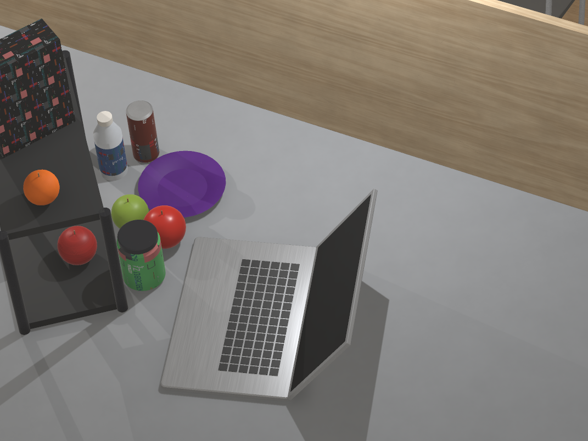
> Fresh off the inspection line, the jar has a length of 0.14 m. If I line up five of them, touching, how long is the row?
0.7 m
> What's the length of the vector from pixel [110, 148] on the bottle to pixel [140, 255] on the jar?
0.29 m
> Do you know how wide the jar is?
0.08 m
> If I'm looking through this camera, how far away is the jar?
4.33 m
